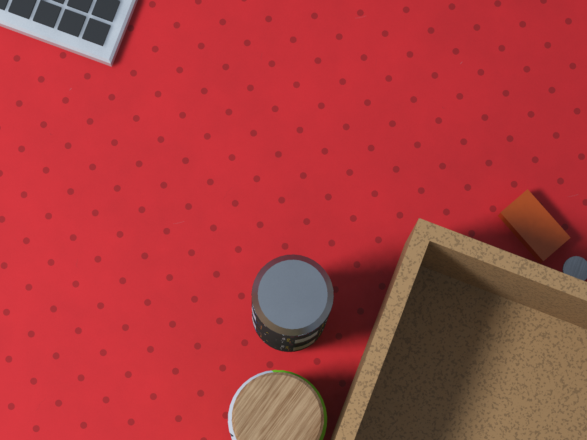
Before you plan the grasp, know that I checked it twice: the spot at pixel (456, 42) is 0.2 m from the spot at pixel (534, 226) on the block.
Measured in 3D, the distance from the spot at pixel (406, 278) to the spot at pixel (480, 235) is 0.19 m.
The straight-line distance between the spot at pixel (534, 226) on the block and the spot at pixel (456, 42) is 0.2 m.
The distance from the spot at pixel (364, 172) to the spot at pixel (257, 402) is 0.29 m.
